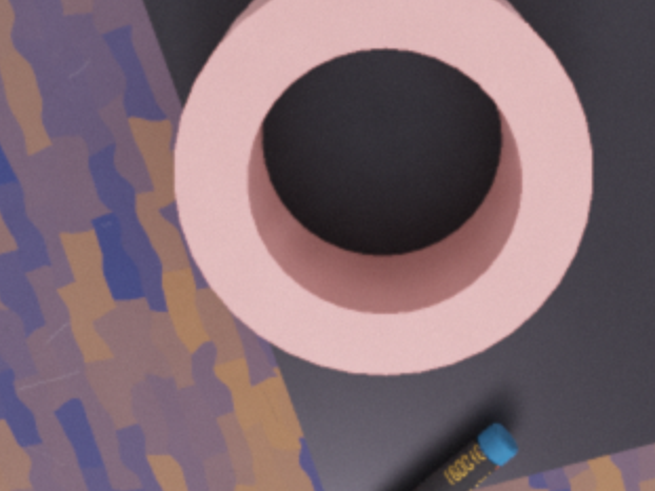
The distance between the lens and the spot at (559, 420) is 15 inches.
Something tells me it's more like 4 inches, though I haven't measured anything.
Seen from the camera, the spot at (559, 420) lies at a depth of 15 inches.
